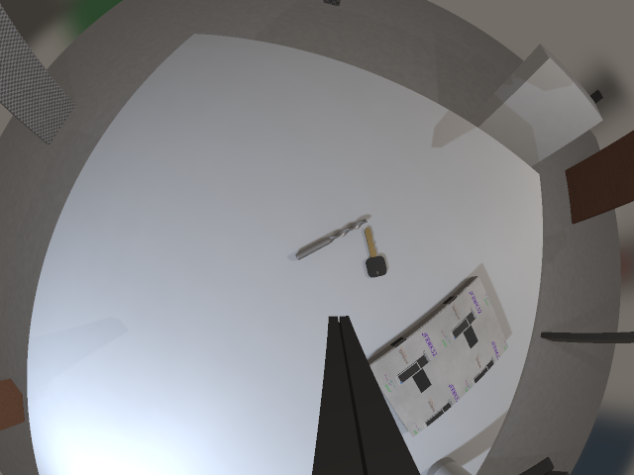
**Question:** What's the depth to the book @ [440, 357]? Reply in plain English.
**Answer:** Measured from the camera, the book @ [440, 357] is 0.235 meters away.

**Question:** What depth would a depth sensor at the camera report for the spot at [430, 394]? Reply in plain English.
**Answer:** The distance between the lens and the spot at [430, 394] is 0.224 meters.

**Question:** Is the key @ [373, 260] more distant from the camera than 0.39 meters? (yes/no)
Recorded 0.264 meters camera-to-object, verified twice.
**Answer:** no

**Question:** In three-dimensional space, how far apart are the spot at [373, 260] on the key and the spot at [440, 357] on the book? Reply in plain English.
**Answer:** Between the spot at [373, 260] on the key and the spot at [440, 357] on the book, the distance is 0.139 meters.

